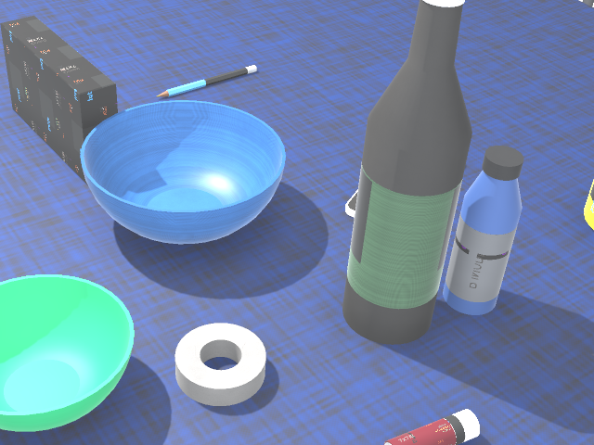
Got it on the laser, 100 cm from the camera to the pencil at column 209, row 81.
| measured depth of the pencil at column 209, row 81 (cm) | 100 |
